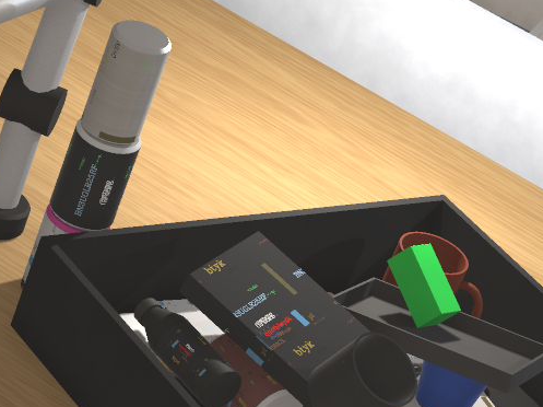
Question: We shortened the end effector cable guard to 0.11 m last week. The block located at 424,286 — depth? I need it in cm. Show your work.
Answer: Actual size ≈ 9.0 cm
Endpoints: (407, 249), (440, 321)
Size in pixels = √((440 − 407)² + (321 − 249)²) = 79 px
Focal length ≈ 2520 px
Depth = focal length × actual size / size in pixels = 2520 × 9.0 / 79 = 287.1 cm
